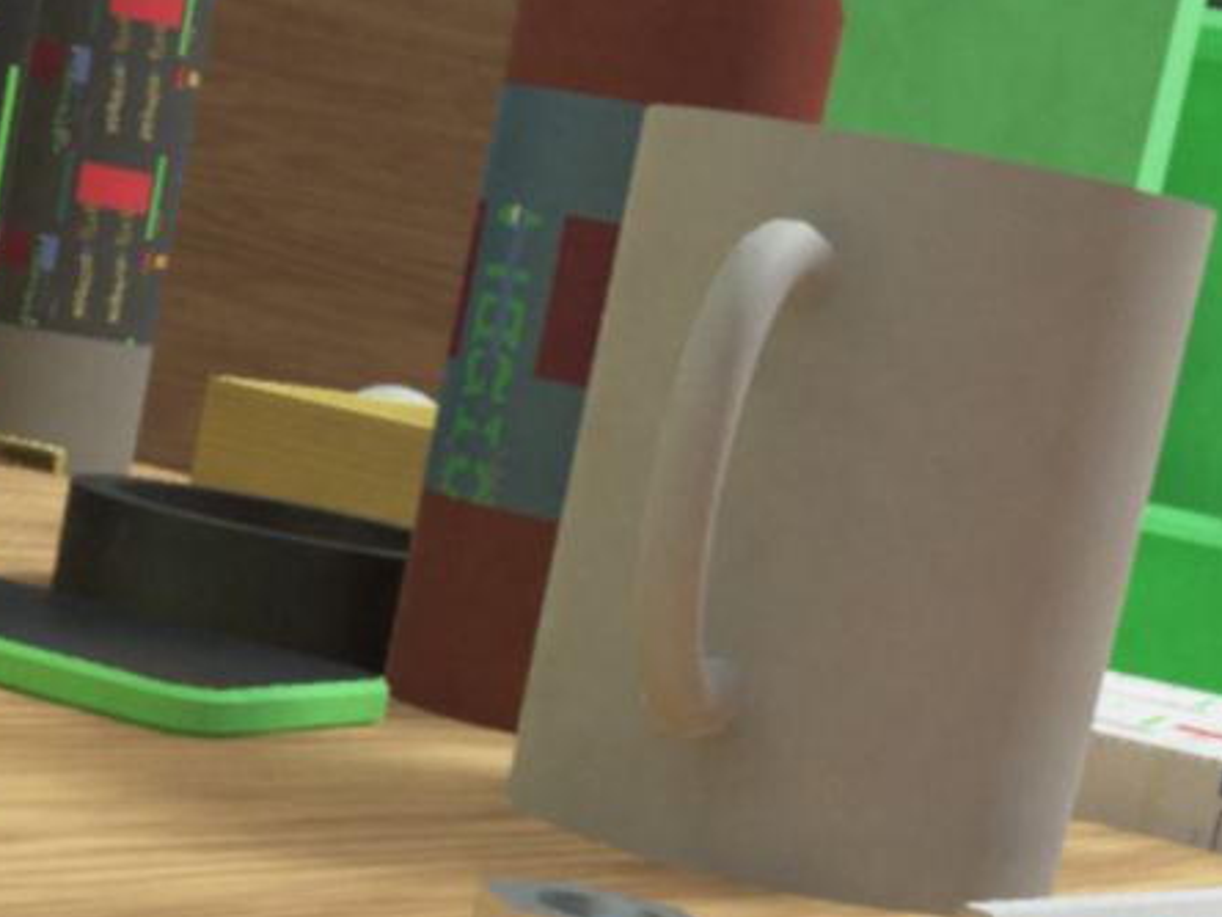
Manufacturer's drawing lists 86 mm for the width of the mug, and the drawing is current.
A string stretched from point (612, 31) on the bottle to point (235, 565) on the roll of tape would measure 126 mm.
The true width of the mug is 86 mm.
